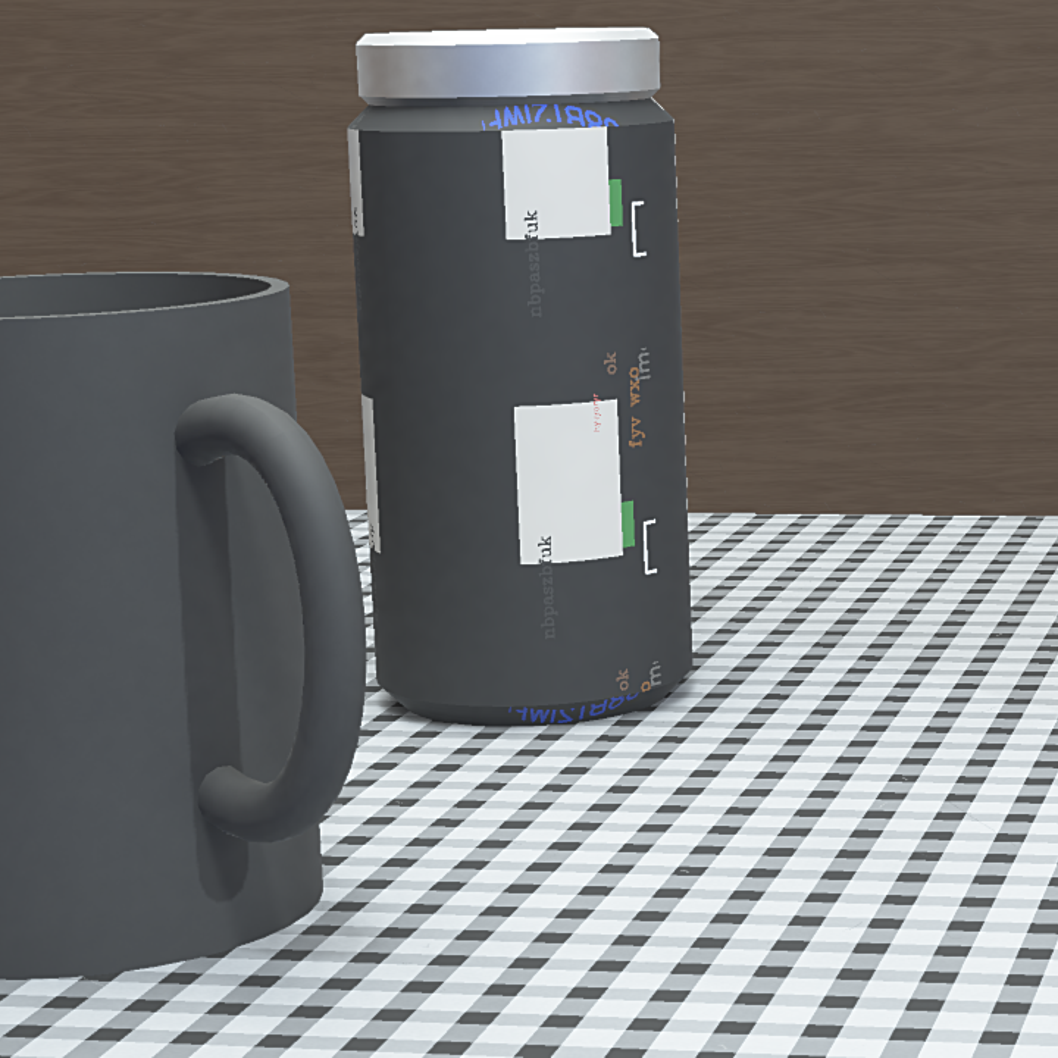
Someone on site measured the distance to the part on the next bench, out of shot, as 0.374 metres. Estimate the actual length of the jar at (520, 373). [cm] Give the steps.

Distance ≈ 65.7 cm
Edges: (507, 30), (531, 725)
Size in the image = √((531 − 507)² + (725 − 30)²) = 695 px
Focal length ≈ 3070 px
Physical size = distance × size in the image ÷ focal length = 65.7 × 695 ÷ 3070 = 14.9 cm
